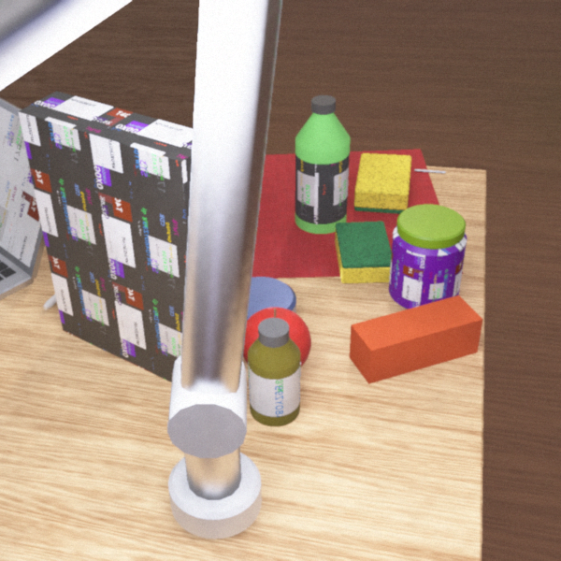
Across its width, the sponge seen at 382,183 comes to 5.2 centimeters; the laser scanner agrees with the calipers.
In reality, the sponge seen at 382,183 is 5.2 centimeters wide.
